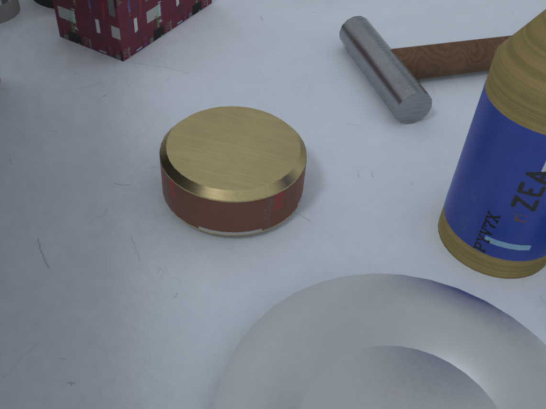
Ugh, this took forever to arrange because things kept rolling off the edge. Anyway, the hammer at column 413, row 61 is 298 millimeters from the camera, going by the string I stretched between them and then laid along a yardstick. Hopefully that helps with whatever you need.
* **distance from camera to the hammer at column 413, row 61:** 298 millimeters.
